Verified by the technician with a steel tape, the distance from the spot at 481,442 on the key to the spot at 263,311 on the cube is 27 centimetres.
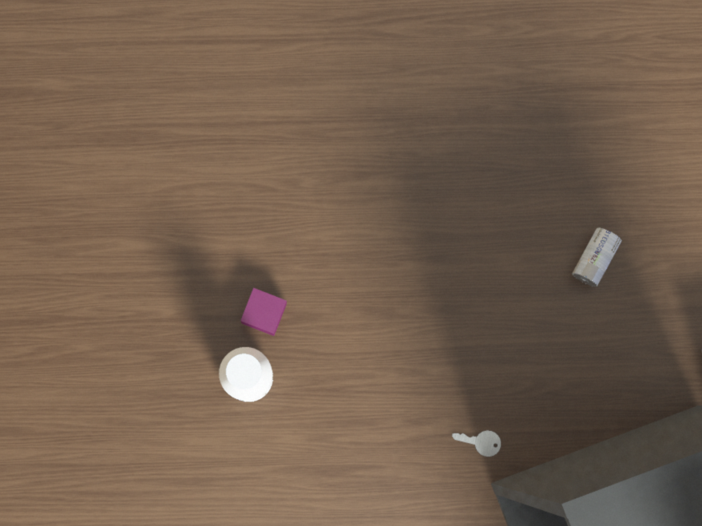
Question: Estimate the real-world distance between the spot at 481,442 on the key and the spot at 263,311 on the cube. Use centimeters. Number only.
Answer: 27

